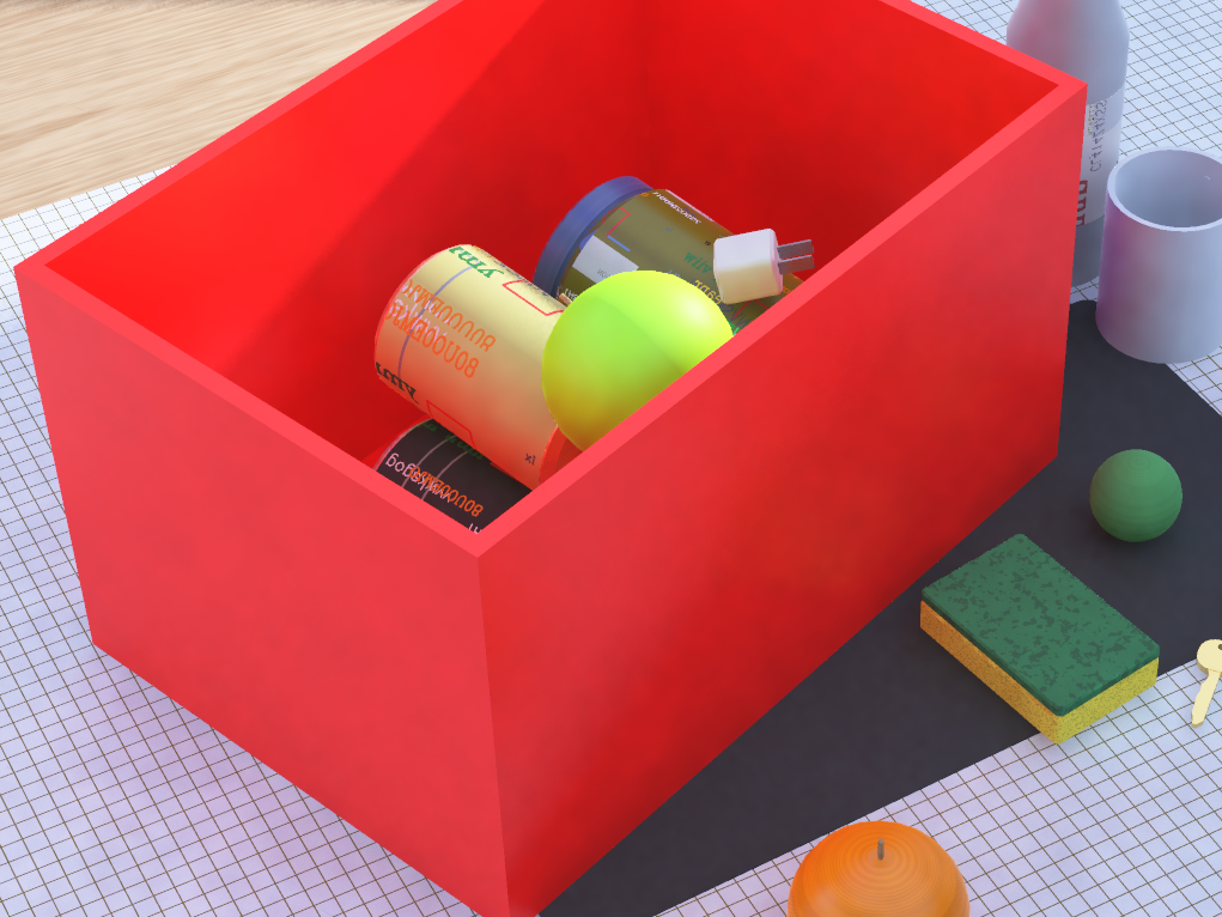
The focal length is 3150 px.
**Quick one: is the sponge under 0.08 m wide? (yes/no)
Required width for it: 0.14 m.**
yes

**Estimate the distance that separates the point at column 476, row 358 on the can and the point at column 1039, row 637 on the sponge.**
A straight line from the point at column 476, row 358 on the can to the point at column 1039, row 637 on the sponge would be 0.28 m long.

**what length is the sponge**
The true length of the sponge, not its pixel size, is 0.1 m.

